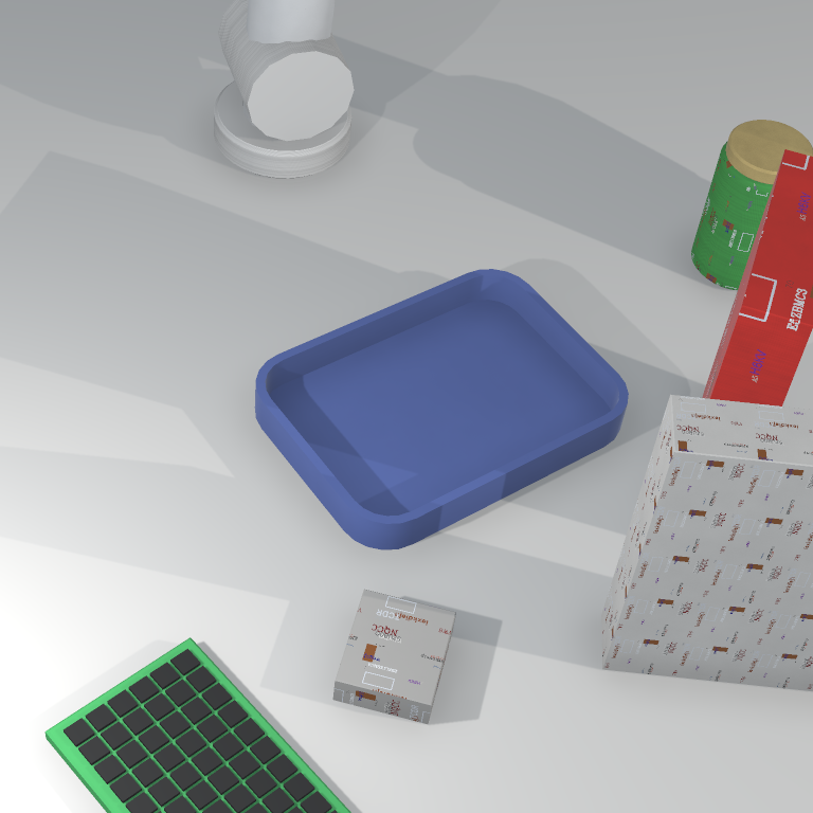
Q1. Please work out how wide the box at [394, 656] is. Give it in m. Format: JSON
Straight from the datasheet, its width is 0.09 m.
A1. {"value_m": 0.09}

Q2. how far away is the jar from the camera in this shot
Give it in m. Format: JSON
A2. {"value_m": 1.83}

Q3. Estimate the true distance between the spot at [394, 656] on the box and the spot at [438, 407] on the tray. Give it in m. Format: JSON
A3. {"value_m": 0.35}

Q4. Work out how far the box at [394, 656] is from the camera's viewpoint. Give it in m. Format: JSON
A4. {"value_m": 1.51}

